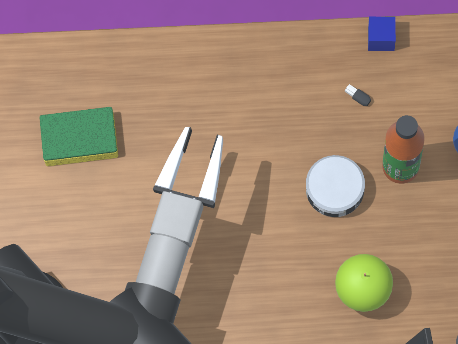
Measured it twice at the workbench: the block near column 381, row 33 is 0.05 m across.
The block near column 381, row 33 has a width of 0.05 m.
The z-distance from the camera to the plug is 3.81 m.
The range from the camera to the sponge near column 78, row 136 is 3.76 m.
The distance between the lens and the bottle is 3.62 m.
